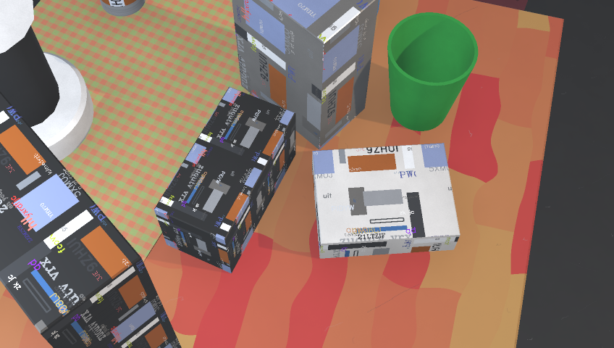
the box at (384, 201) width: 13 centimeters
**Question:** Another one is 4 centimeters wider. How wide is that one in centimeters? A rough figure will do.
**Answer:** 17 centimeters

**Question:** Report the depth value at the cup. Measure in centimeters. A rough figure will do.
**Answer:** About 84 centimeters

